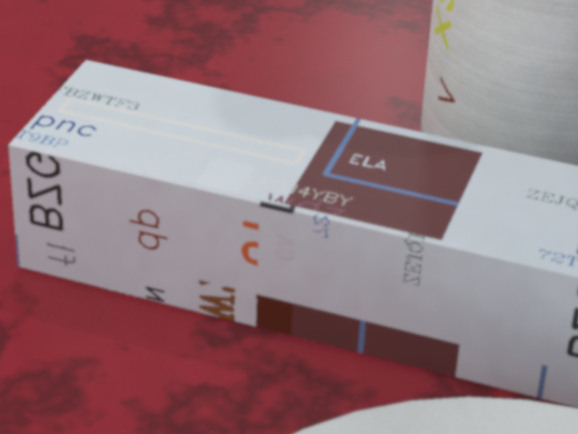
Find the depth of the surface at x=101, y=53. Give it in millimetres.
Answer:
Around 511 mm.
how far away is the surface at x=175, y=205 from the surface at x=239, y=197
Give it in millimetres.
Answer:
Around 17 mm.
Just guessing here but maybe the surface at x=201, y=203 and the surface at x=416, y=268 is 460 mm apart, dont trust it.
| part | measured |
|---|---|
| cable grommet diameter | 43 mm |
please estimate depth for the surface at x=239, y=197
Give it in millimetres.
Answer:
383 mm from the camera.
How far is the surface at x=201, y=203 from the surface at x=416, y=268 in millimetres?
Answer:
Straight line: 54 mm.
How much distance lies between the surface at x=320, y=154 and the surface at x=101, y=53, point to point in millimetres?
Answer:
Roughly 136 mm in a straight line.
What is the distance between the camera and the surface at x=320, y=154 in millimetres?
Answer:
398 mm or so.
